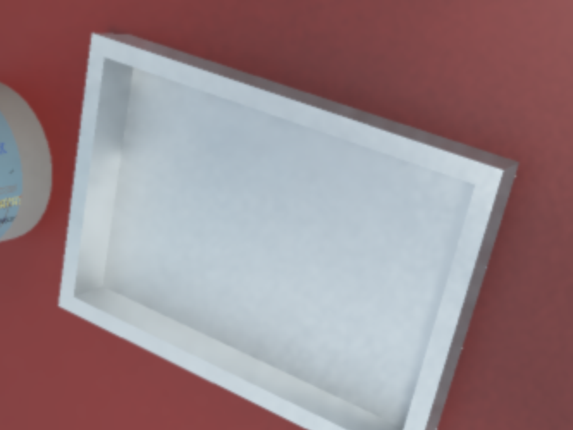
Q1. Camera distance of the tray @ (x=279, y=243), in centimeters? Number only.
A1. 27.8

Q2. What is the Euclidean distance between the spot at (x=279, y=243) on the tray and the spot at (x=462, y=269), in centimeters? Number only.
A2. 7.5

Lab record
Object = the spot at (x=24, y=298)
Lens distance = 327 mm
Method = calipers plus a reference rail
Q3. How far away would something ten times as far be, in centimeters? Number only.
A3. 327

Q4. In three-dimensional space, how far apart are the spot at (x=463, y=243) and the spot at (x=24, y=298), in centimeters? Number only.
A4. 19.6

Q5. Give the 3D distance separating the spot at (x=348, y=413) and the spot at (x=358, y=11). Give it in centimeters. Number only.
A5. 12.6

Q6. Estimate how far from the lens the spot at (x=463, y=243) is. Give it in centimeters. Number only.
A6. 20.8

